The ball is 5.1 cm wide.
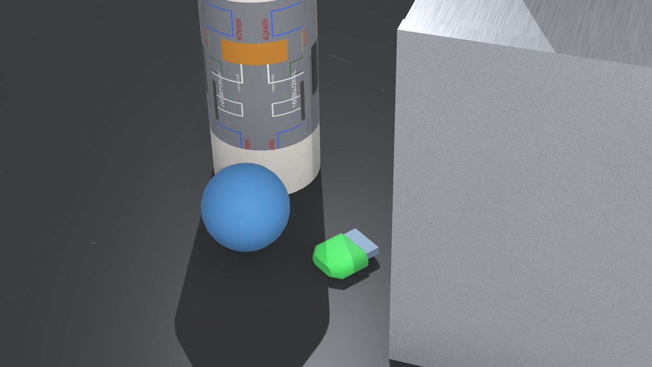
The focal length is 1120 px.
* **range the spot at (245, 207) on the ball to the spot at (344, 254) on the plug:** 6.4 cm
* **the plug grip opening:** 3.5 cm
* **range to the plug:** 64.8 cm
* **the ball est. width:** 5.1 cm
